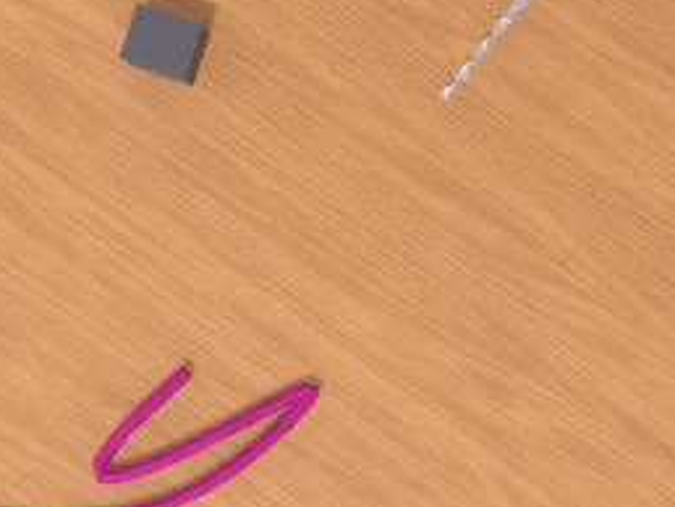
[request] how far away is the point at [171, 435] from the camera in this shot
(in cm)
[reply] 42.8 cm
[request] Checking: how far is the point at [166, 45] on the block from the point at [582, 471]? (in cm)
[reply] 19.9 cm
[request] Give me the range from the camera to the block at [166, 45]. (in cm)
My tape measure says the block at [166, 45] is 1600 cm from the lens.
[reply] About 42.9 cm, going by the photo. Is 1600 cm a typo?
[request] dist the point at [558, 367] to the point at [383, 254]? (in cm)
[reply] 7.1 cm
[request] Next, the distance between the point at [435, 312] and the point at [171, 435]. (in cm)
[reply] 10 cm
